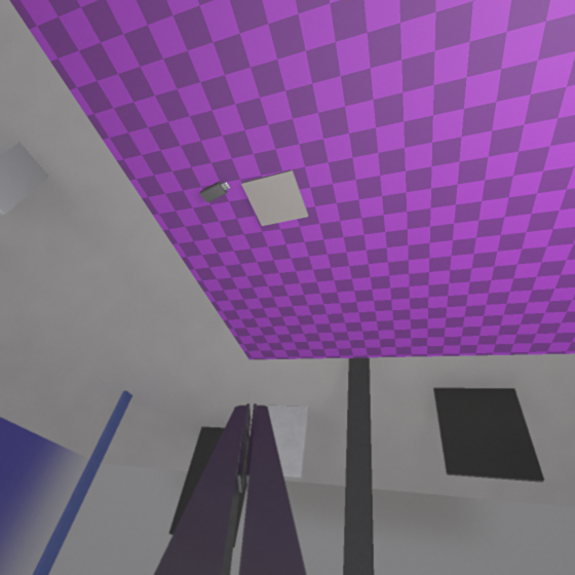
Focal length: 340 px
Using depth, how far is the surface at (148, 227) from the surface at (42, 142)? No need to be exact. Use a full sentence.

Between the surface at (148, 227) and the surface at (42, 142), the distance is 0.45m.

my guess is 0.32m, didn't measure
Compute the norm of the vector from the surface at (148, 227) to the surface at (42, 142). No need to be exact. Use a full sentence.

Taking depth into account, the surface at (148, 227) and the surface at (42, 142) are 0.45m apart.

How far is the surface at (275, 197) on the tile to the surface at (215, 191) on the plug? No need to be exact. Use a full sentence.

Going straight from the surface at (275, 197) on the tile to the surface at (215, 191) on the plug covers 0.06m.

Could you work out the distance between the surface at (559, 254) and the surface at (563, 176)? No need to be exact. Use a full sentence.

A string stretched from the surface at (559, 254) to the surface at (563, 176) would measure 0.1m.

